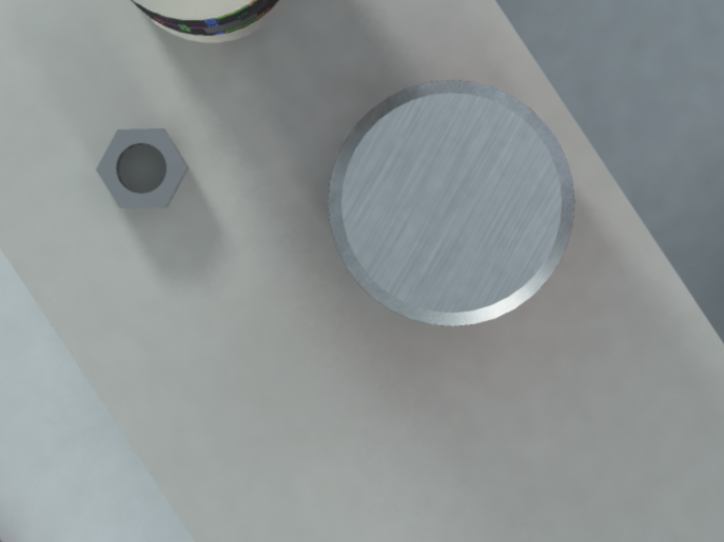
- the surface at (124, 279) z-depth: 49 in
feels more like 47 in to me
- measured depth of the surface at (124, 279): 49 in
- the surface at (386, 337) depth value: 49 in
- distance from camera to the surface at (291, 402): 49 in
